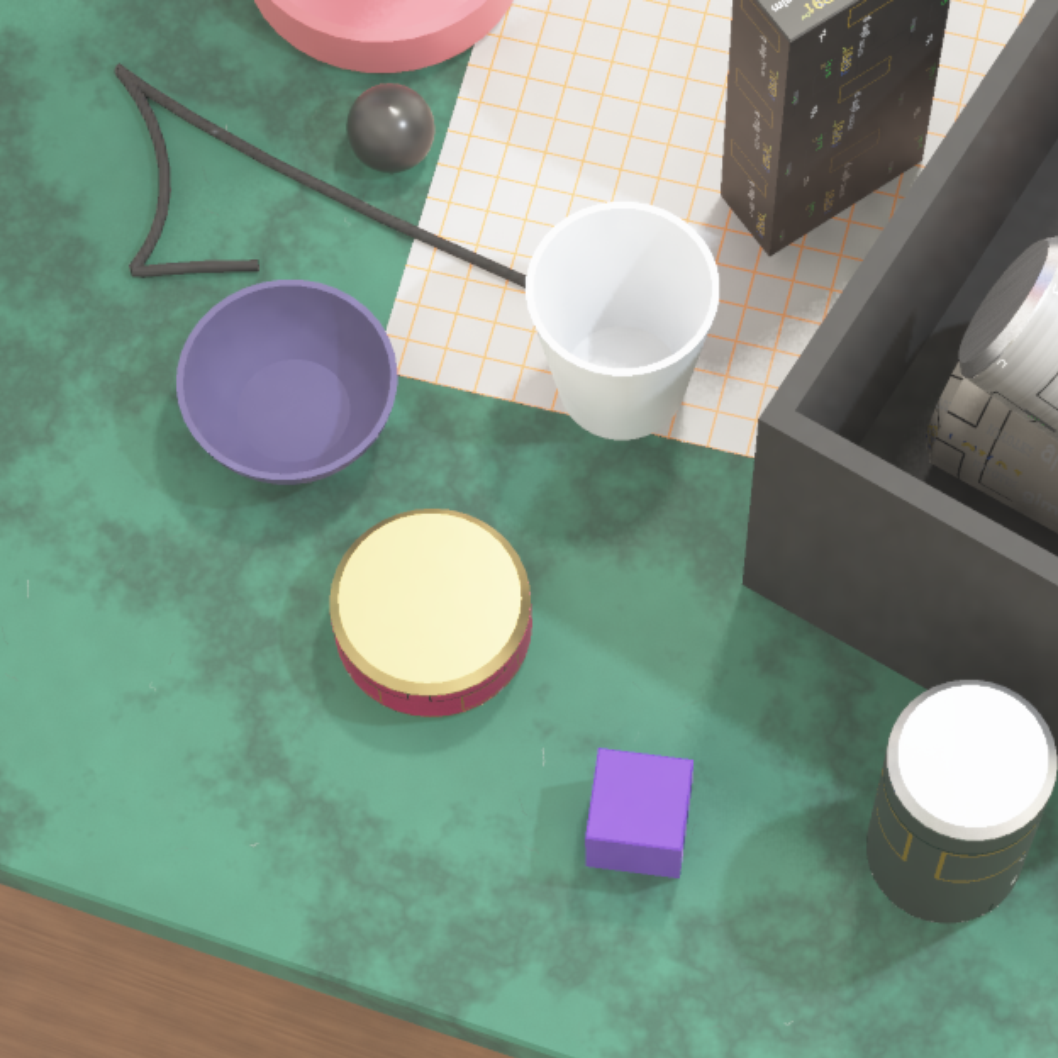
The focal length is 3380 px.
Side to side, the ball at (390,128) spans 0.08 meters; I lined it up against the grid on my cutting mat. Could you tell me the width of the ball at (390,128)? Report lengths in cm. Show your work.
Actual size = 8.0 cm (from the question)
So the width is 8.0 cm.
